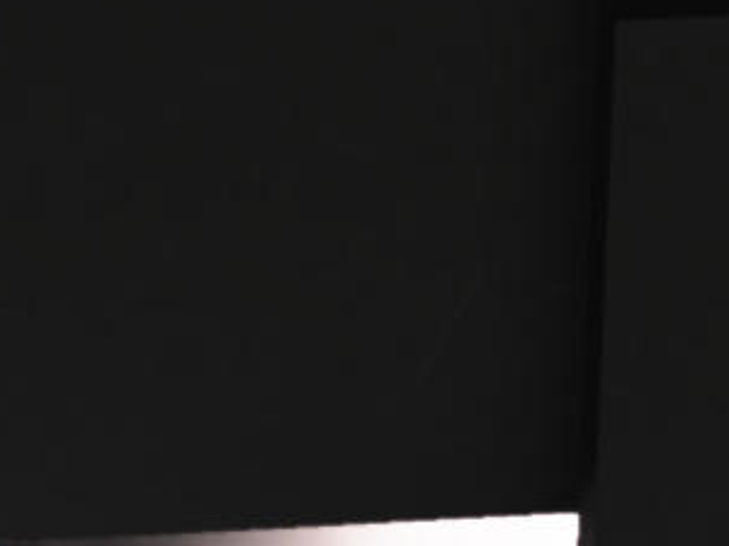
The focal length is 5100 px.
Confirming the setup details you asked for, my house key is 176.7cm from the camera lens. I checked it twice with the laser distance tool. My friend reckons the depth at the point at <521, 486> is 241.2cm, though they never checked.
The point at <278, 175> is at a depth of 115.9cm.
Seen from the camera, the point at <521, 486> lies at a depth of 121.2cm.
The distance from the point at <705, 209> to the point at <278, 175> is 9.8cm.
